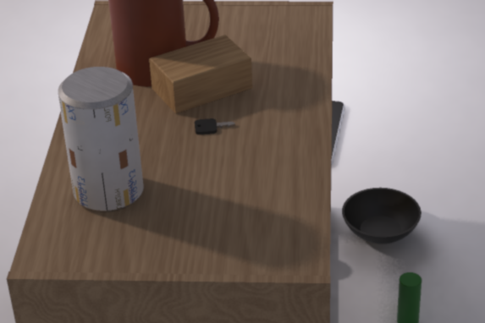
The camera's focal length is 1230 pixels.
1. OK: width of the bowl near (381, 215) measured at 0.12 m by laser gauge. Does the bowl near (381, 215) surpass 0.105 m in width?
Yes.
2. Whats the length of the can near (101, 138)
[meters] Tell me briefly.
0.16 m.
